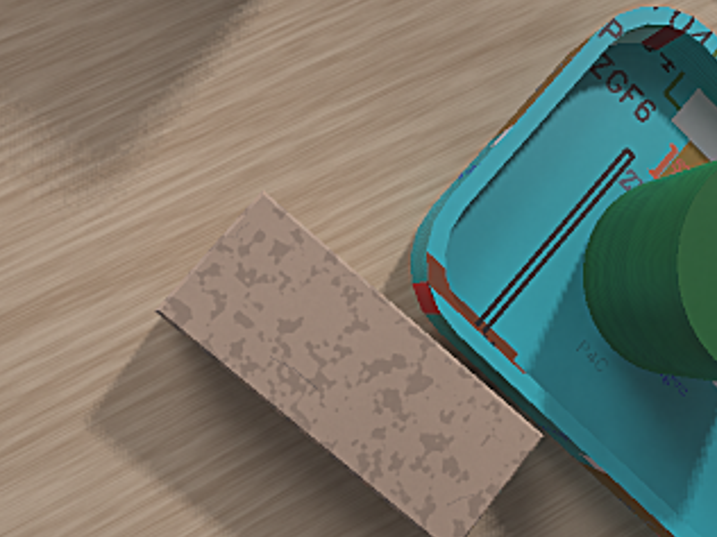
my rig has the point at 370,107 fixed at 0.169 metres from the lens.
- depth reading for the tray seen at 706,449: 0.176 metres
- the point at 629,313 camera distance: 0.155 metres
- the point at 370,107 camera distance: 0.169 metres
